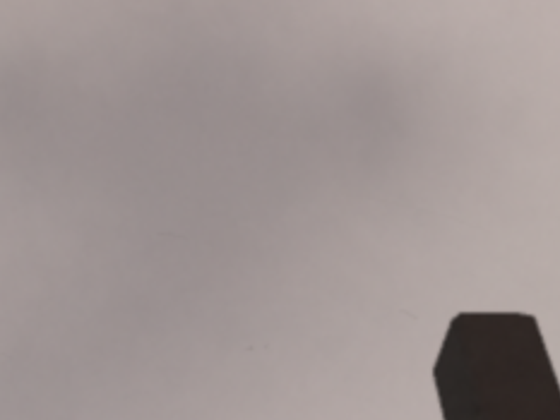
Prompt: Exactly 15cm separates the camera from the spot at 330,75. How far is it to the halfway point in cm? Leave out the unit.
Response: 7.5

